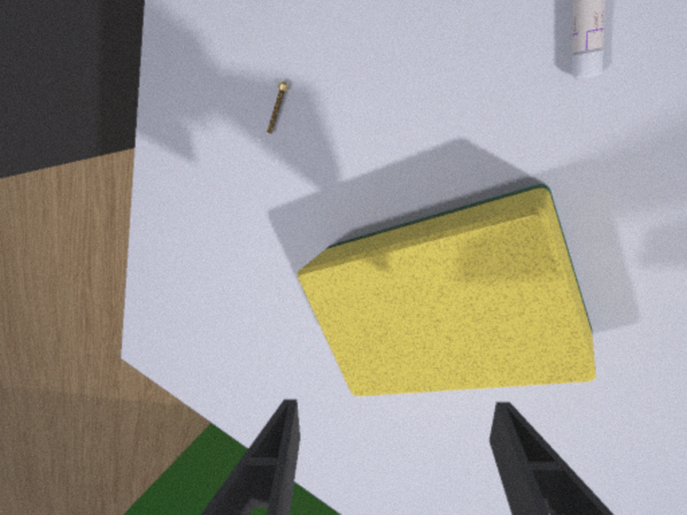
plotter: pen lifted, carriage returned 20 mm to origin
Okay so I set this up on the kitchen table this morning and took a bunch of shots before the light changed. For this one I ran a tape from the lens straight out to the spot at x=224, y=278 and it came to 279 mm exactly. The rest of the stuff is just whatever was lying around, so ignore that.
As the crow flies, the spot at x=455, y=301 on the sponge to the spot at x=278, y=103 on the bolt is 124 mm.
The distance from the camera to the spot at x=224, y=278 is 279 mm.
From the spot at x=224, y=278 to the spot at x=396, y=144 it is 144 mm.
